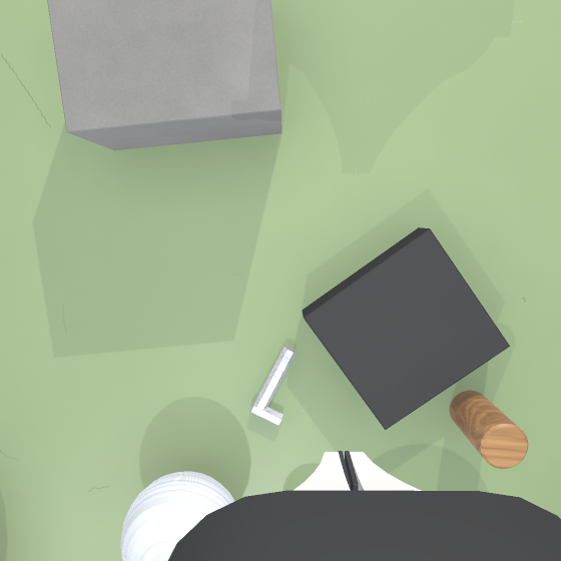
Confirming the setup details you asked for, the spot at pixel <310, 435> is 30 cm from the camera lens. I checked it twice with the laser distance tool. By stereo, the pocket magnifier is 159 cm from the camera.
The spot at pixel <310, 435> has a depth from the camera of 30 cm.
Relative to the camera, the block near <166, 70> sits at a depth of 21 cm.
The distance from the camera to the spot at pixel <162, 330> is 29 cm.
